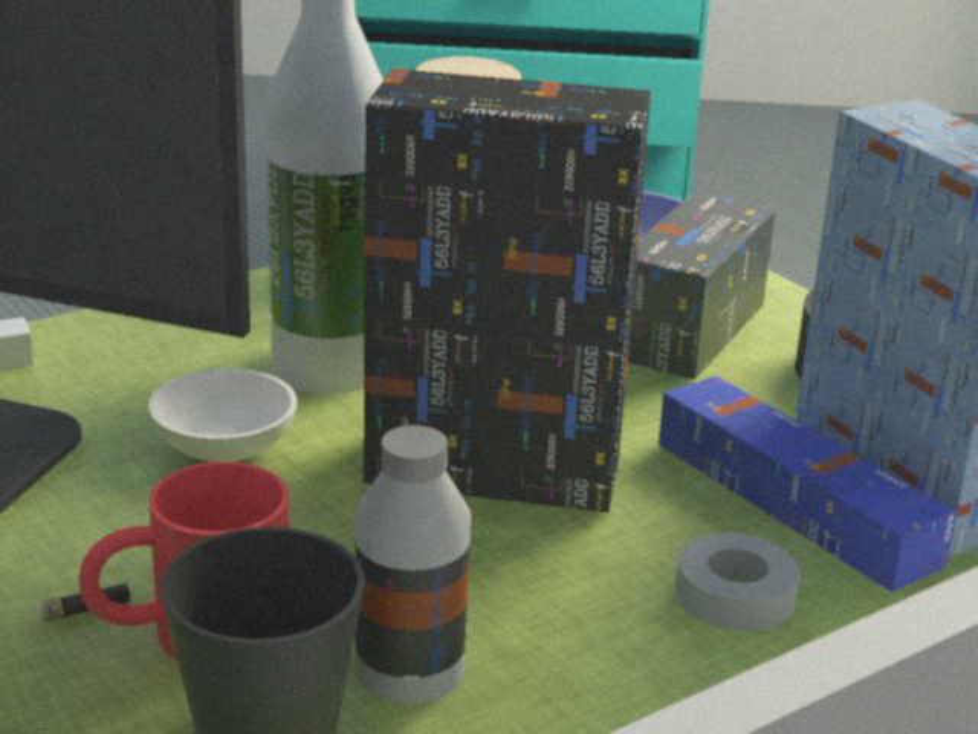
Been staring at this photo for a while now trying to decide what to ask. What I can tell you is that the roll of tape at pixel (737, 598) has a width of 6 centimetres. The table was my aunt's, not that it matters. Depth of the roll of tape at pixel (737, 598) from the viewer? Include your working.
True size ≈ 6.0 cm (as stated)
Endpoints: (678, 573), (796, 590)
Size in the image = √((796 − 678)² + (590 − 573)²) = 119 px
Focal length ≈ 1650 px
Distance = focal length × true size / size in the image = 1650 × 6.0 / 119 = 83.2 cm
